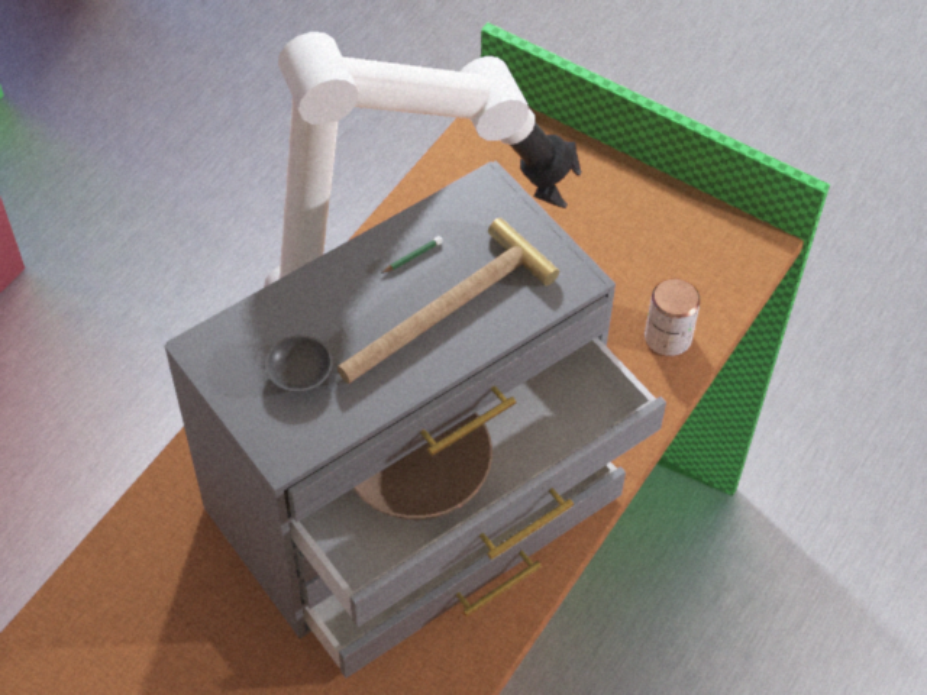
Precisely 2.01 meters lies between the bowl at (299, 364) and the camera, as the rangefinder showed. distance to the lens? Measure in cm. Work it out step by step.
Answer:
Distance: about 201.0 cm (as stated)
So the depth is 201.0 cm.
